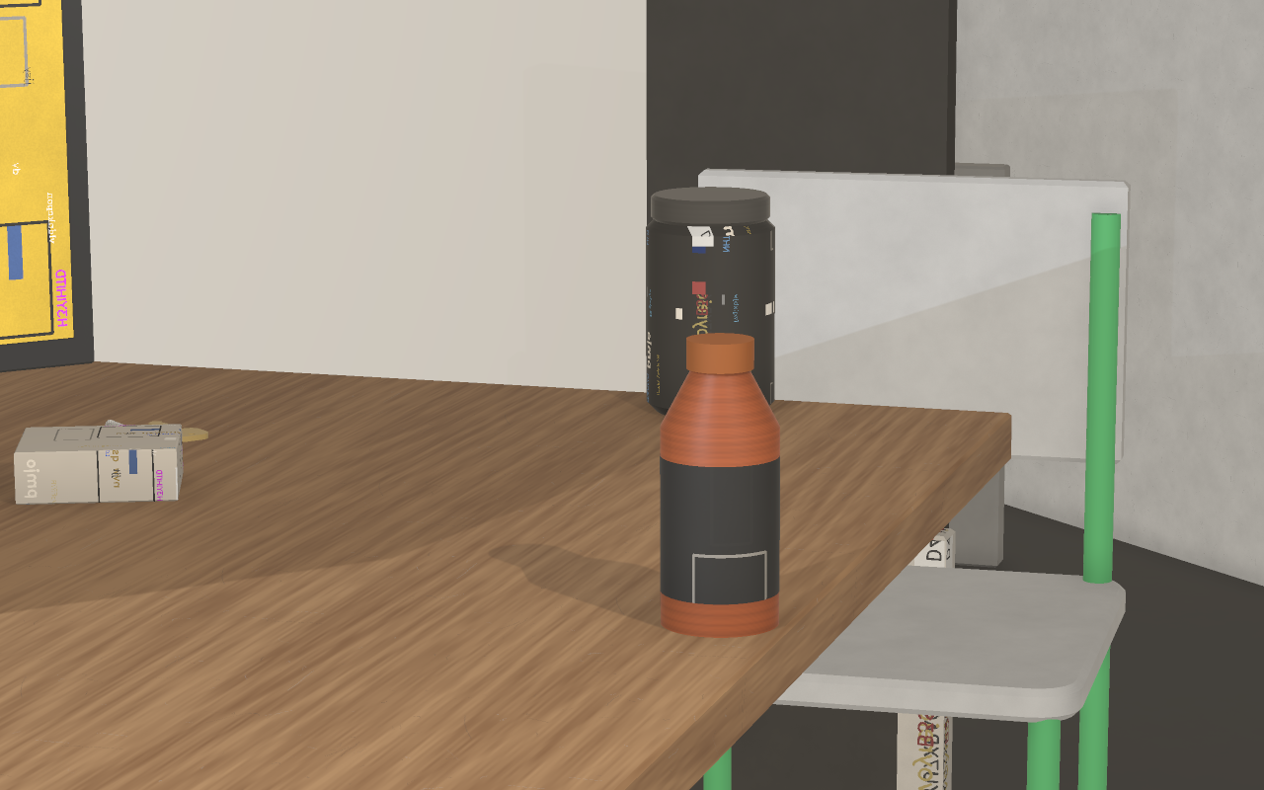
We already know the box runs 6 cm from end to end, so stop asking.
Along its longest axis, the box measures 6 cm.
